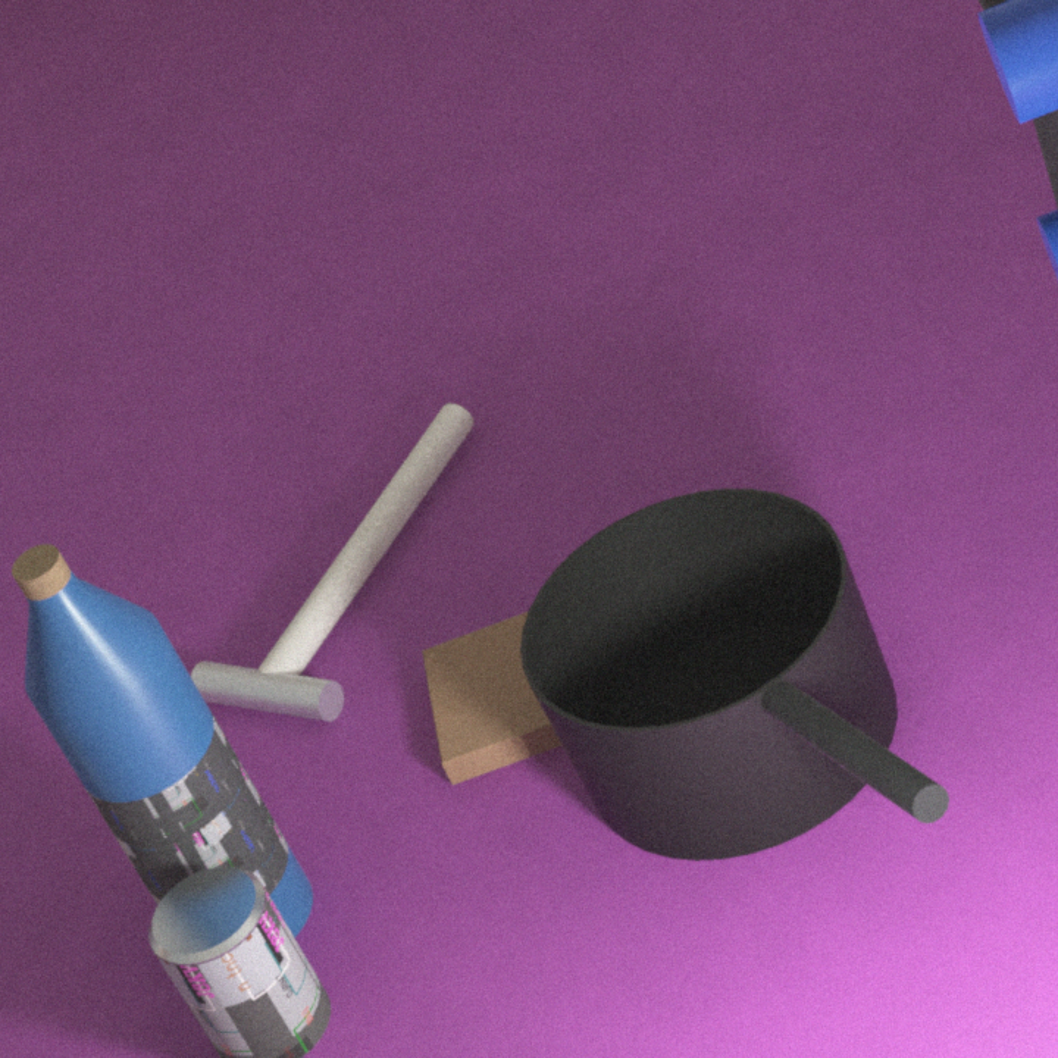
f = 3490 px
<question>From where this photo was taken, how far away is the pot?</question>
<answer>The range from the camera to the pot is 7.2 feet.</answer>
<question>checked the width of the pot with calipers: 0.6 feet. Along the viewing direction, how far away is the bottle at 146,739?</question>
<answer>The camera is separated from the bottle at 146,739 by 6.4 feet.</answer>
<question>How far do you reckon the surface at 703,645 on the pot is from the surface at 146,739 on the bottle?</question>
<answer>The segment joining the surface at 703,645 on the pot and the surface at 146,739 on the bottle has a length of 1.2 feet.</answer>
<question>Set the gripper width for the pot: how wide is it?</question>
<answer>The width of the pot is 0.6 feet.</answer>
